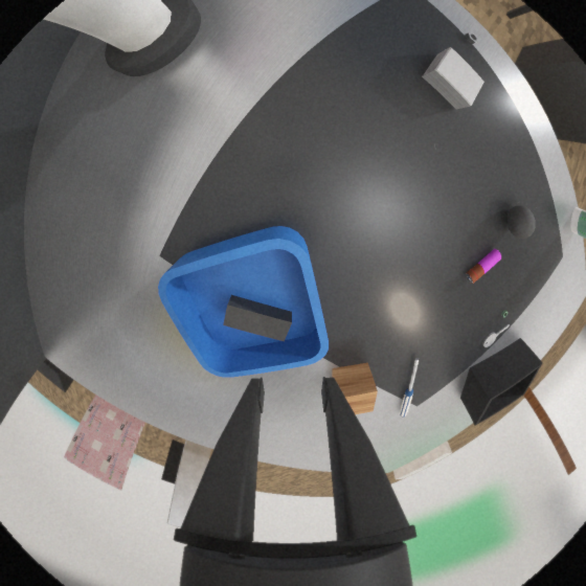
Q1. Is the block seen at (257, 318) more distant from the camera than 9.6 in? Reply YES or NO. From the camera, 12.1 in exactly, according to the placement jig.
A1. YES

